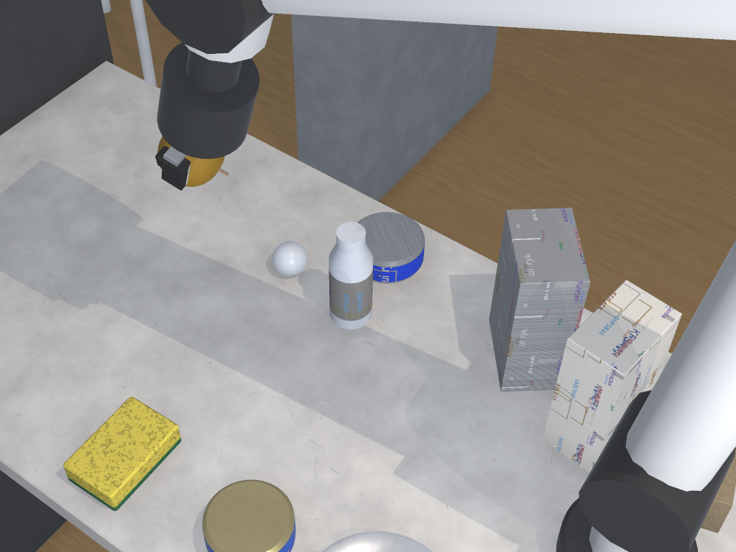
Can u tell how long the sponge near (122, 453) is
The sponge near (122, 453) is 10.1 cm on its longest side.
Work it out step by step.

Actual span ≈ 10.1 cm, as given
Answer: 10.1 cm
